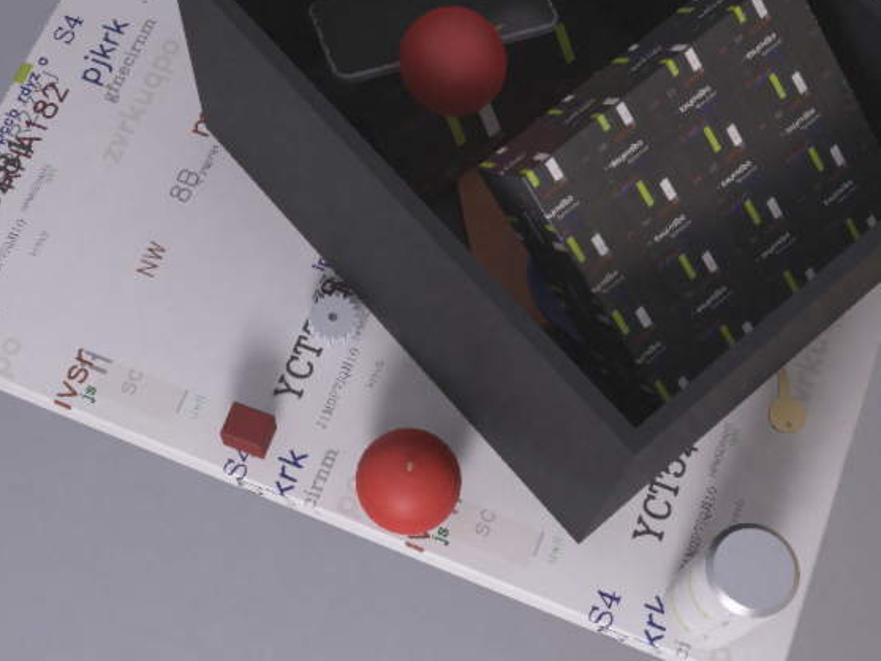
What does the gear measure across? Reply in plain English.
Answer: I'd say 0.032 meters.
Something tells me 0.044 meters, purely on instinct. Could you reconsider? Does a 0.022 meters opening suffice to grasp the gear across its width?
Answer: No.
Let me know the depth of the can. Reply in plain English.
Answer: 0.805 meters or so.
